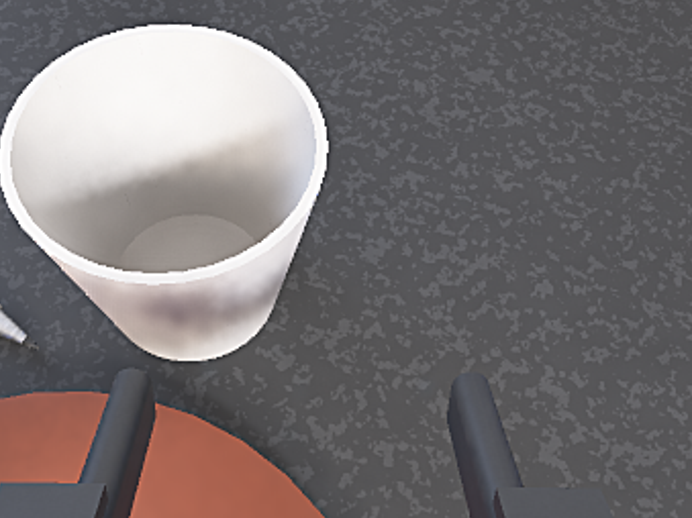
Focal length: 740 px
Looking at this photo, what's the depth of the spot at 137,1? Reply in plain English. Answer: Around 340 millimeters.
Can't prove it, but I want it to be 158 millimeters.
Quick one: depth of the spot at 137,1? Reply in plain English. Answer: The camera is 340 millimeters from the spot at 137,1.
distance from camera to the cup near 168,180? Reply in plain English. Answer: About 264 millimeters.
